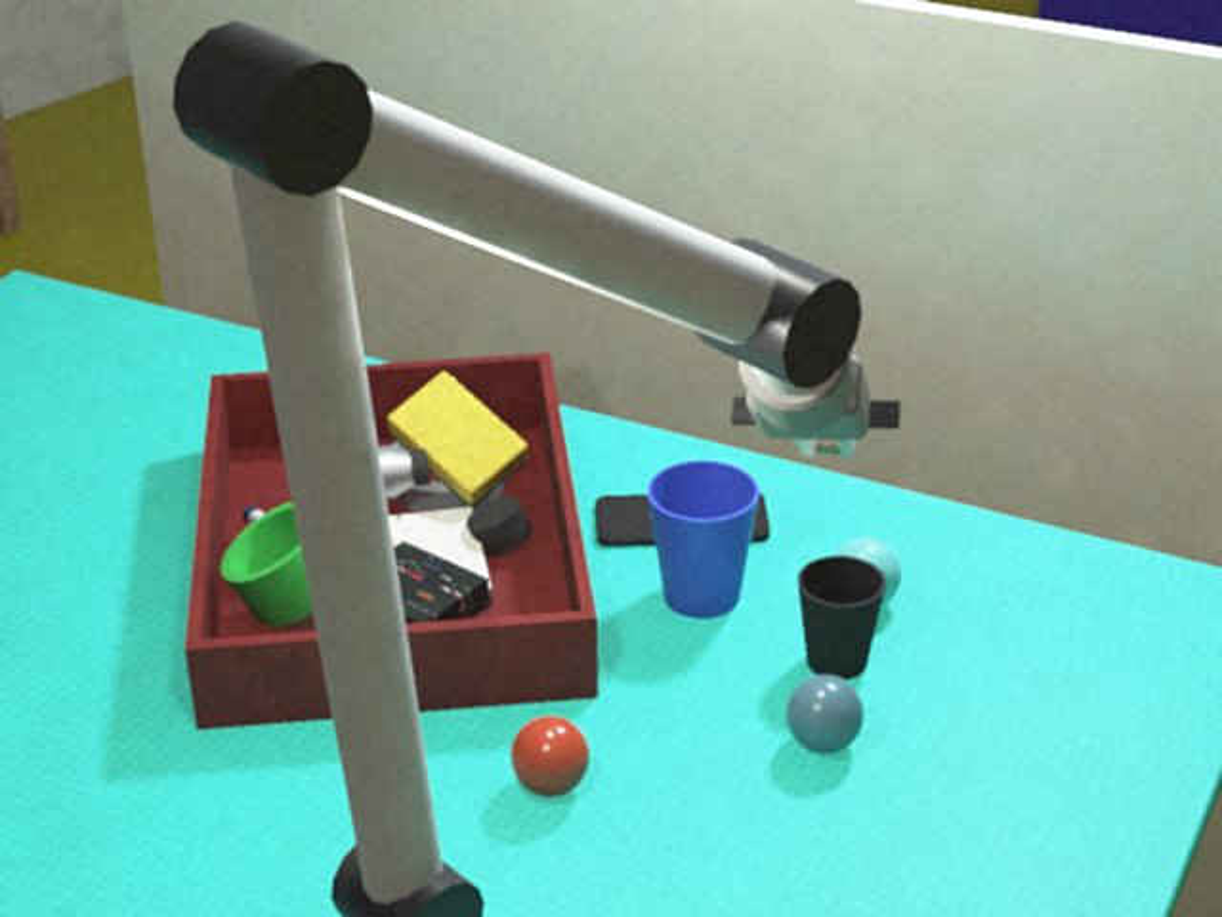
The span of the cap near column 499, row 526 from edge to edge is 0.04 m.
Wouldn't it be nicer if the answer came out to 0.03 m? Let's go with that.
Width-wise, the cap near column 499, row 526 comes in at 0.04 m.
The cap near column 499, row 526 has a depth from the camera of 1.74 m.
